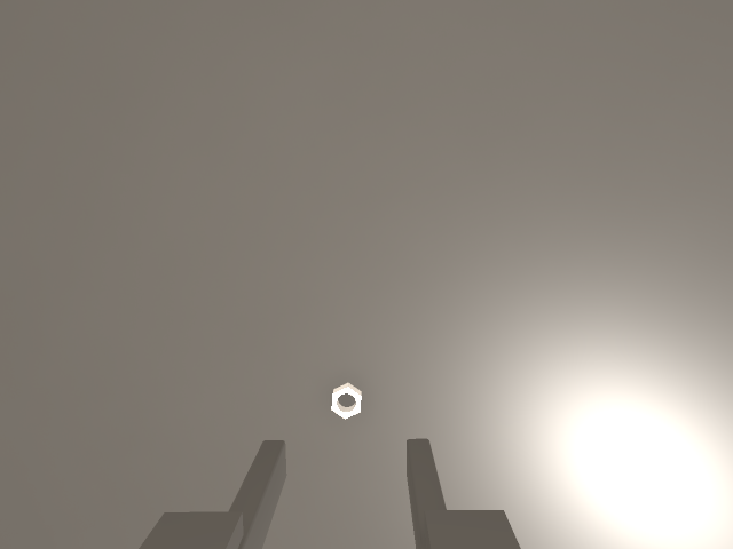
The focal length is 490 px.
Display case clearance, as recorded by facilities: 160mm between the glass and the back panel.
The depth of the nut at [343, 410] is 221mm.
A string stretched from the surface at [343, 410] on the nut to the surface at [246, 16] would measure 179mm.
